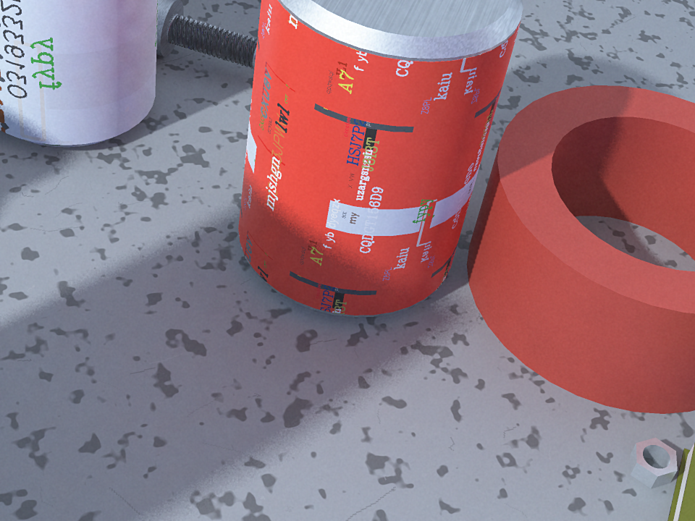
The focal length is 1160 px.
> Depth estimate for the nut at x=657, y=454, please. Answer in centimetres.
36
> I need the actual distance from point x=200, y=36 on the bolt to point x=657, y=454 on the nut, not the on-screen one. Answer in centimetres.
23.4
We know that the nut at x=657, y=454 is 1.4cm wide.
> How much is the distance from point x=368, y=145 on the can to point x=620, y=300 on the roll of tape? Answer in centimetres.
8.5
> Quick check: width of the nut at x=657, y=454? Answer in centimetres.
1.4
